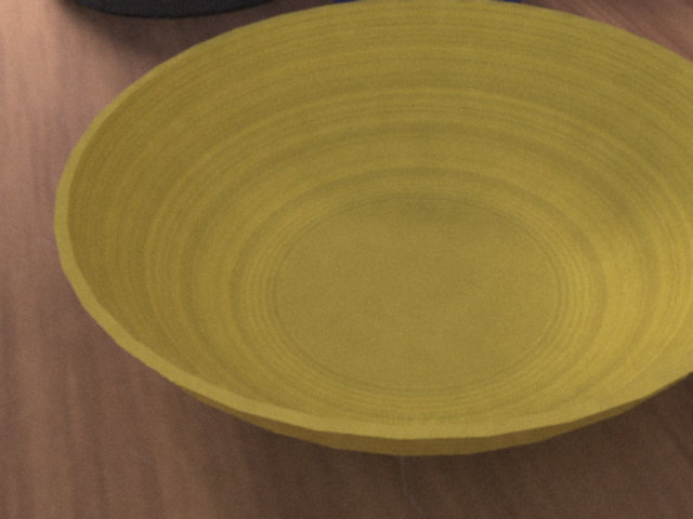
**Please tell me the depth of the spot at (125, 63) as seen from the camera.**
Around 366 mm.

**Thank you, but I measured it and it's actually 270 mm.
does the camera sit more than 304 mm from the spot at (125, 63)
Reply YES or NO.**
NO

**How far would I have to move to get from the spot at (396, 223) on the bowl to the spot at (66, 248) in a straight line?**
It comes to 76 mm.

